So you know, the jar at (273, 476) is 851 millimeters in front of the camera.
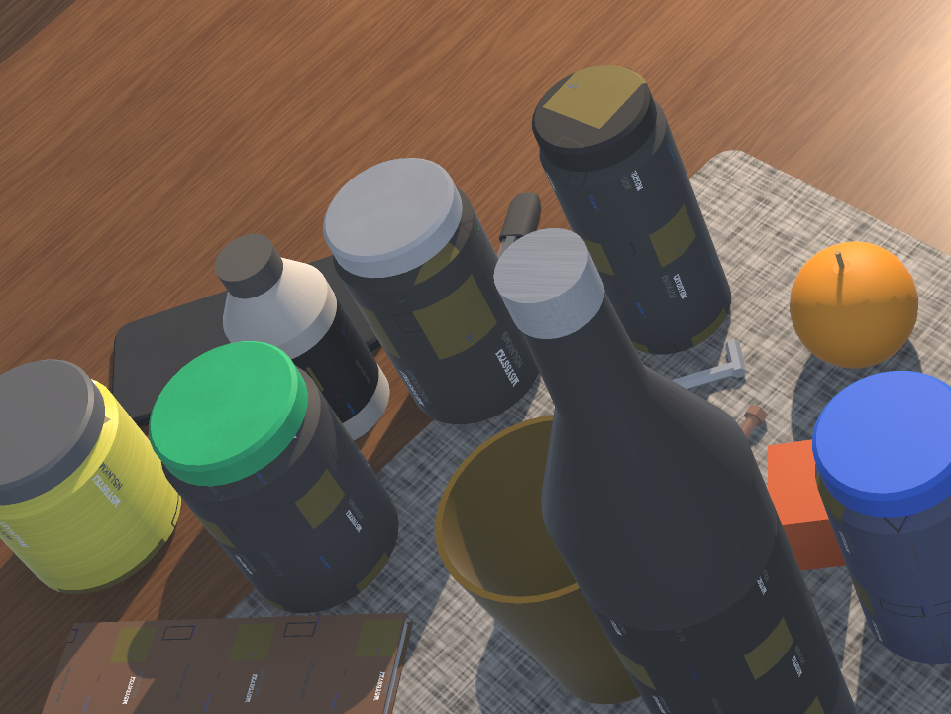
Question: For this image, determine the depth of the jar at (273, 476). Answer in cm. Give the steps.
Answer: Depth ≈ 85.1 cm (your figure)
Answer: 85.1 cm
